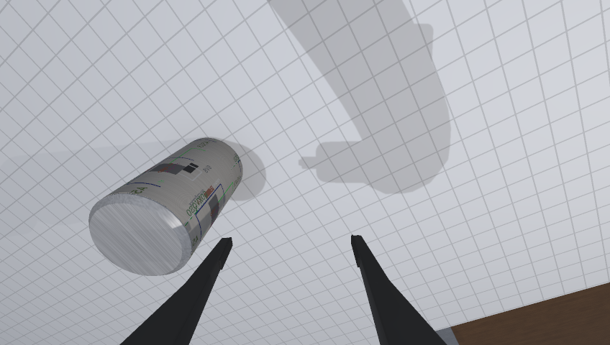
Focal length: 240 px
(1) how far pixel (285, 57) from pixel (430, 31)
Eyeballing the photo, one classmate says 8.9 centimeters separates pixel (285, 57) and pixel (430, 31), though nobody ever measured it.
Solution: ~12.2 centimeters
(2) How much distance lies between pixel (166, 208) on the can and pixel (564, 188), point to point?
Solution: ~36.5 centimeters
